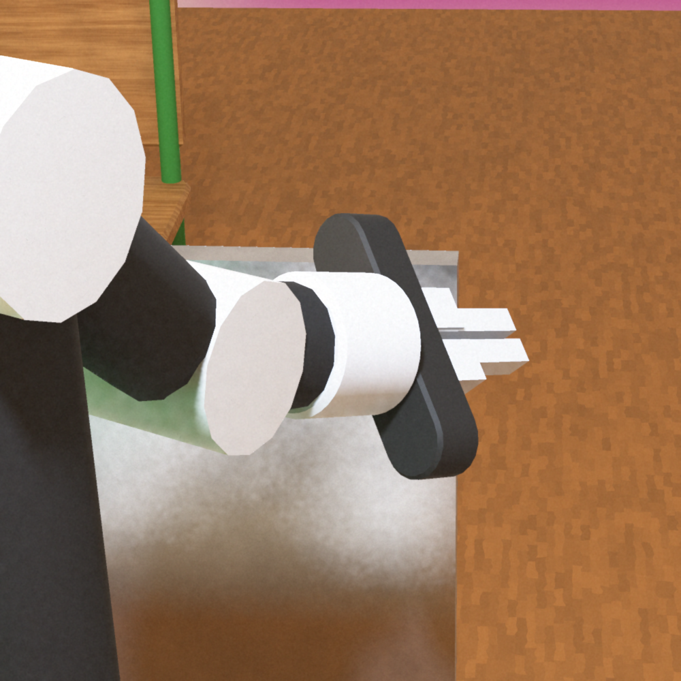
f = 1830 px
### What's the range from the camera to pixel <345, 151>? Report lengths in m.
3.995 m

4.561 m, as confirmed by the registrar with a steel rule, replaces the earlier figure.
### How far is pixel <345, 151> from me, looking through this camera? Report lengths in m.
4.561 m

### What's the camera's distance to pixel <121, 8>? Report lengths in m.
2.802 m

